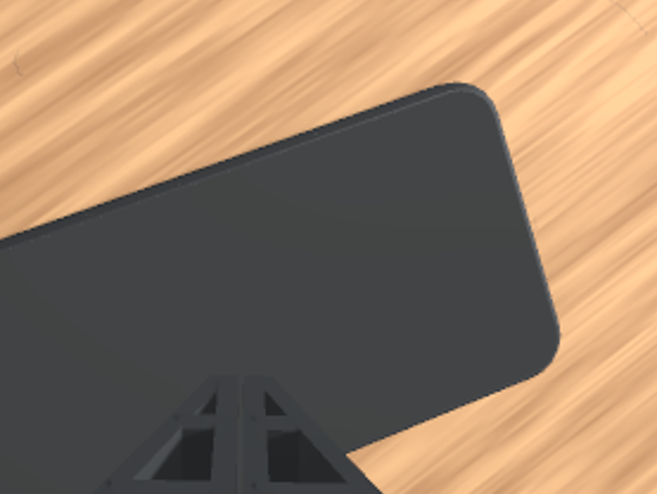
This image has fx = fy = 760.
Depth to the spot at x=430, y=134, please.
roughly 0.176 metres
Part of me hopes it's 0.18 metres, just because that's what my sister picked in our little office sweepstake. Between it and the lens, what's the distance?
roughly 0.176 metres
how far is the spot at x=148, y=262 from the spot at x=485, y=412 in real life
roughly 0.094 metres
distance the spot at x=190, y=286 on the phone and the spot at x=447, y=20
roughly 0.087 metres
